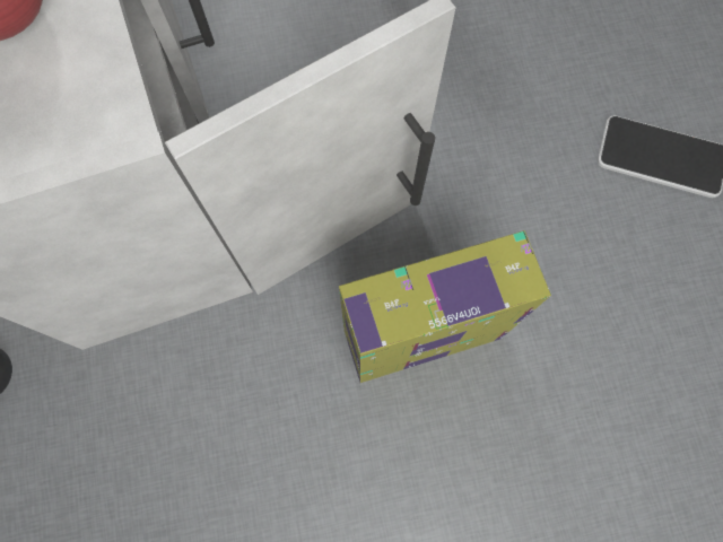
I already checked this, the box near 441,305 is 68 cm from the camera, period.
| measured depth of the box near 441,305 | 68 cm |
